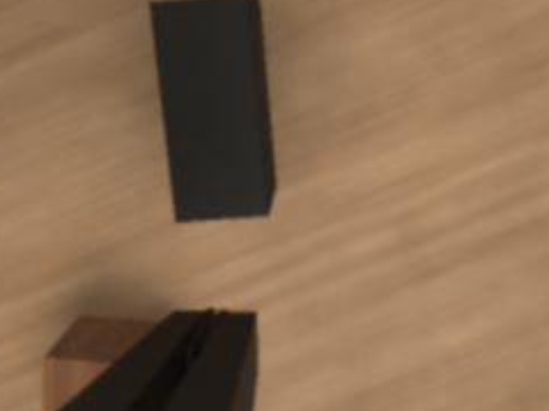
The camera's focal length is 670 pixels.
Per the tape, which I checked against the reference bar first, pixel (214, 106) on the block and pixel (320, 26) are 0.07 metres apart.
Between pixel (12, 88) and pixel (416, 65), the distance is 0.18 metres.
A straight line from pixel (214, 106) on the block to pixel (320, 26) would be 0.07 metres long.
